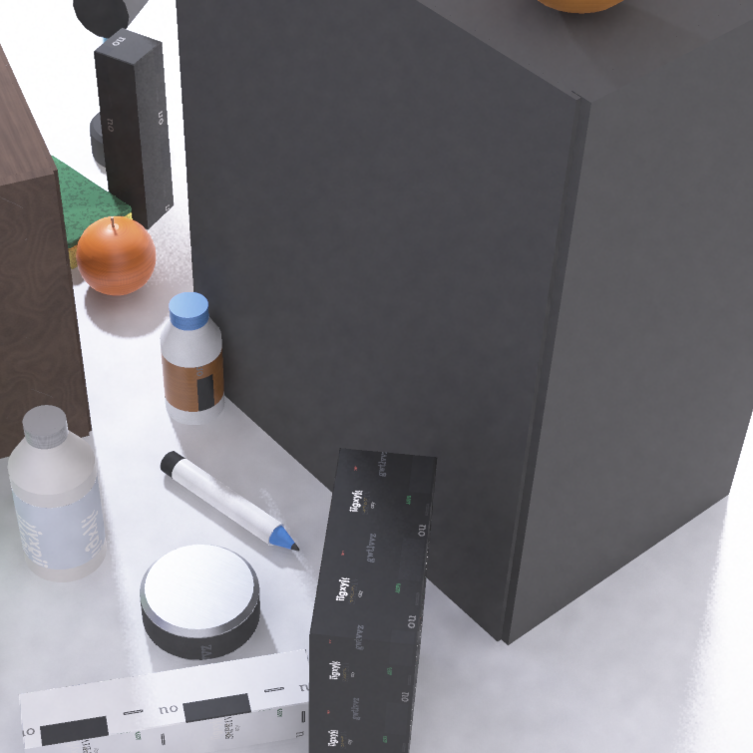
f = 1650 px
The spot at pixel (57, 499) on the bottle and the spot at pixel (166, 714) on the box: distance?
About 6.8 inches

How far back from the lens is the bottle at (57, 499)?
About 45.2 inches

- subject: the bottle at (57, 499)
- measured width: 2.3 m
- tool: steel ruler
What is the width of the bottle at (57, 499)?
That 2.3 m doesn't fit this picture. I'd estimate 2.3 inches.

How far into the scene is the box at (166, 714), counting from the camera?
About 42.8 inches

